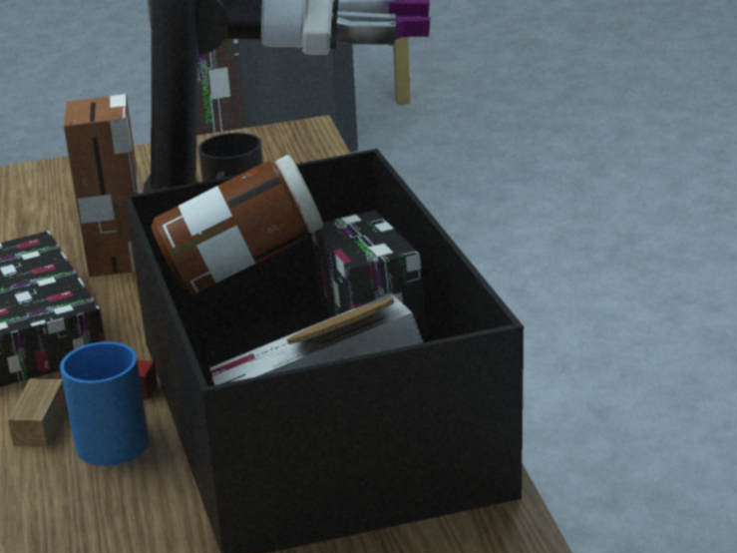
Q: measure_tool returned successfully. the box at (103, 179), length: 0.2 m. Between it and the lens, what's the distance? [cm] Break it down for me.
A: True size = 20.0 cm (from the question)
Opposite edges: (93, 98), (118, 273)
Size in the image = sqrt((118 - 93)**2 + (273 - 98)**2) = 177 px
Focal length ~ 1470 px
Distance = focal length * true size / size in the image = 1470 * 20.0 / 177 = 166.1 cm
